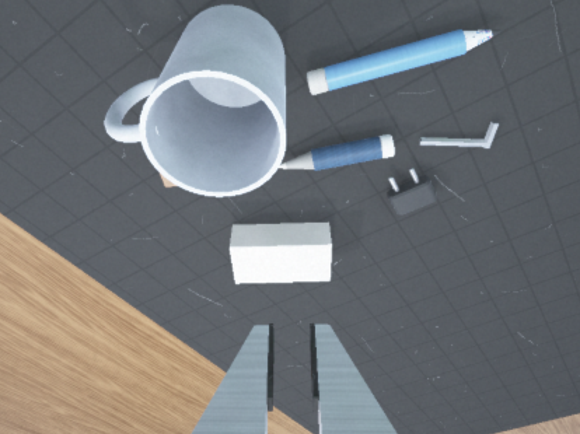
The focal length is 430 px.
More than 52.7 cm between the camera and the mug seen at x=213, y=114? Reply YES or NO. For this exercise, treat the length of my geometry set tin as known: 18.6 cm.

NO.

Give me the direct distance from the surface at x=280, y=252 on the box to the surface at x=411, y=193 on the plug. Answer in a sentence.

My estimate is 13.1 cm.

